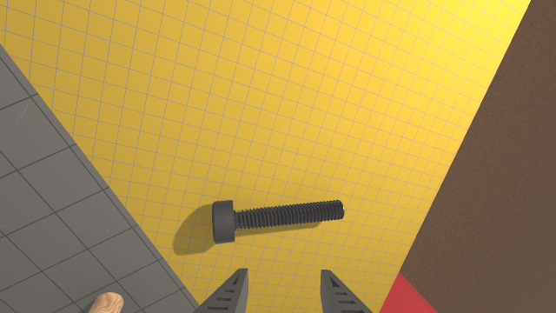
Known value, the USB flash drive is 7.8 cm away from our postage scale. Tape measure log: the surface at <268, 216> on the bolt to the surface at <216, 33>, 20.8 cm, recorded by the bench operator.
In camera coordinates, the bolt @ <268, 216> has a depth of 29.6 cm.
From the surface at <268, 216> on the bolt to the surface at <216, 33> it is 20.8 cm.
